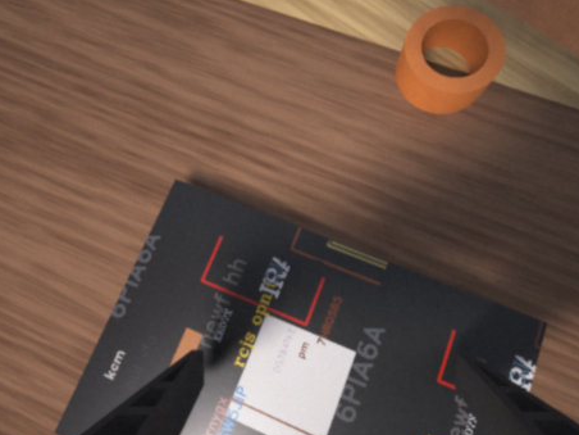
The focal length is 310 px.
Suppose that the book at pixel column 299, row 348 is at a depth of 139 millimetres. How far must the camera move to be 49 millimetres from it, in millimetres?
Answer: 90 millimetres.
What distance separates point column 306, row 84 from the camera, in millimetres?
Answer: ~176 millimetres.
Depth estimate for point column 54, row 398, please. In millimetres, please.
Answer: ~156 millimetres.
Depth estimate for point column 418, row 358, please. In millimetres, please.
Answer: ~133 millimetres.
